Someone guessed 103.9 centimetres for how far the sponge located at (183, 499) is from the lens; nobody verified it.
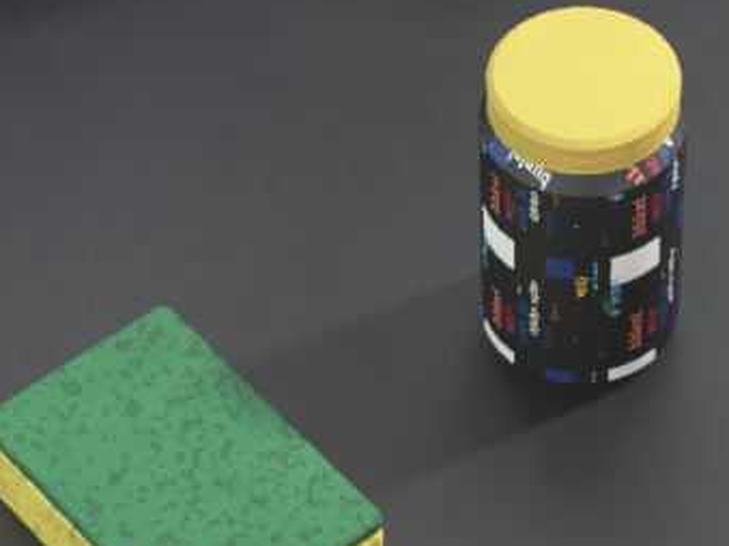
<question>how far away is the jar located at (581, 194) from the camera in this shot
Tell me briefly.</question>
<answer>Looks like 115.3 centimetres.</answer>
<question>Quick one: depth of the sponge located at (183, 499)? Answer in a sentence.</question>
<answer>The camera is 116 centimetres from the sponge located at (183, 499).</answer>
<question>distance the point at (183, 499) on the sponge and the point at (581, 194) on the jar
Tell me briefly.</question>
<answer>Roughly 14.8 centimetres in a straight line.</answer>
